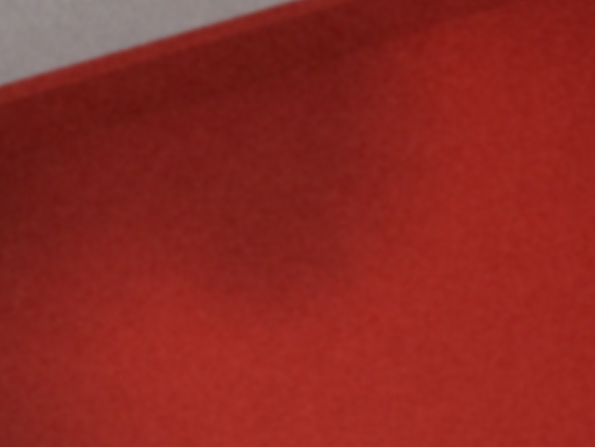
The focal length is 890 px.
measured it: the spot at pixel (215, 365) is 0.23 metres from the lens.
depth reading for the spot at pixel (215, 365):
0.23 metres
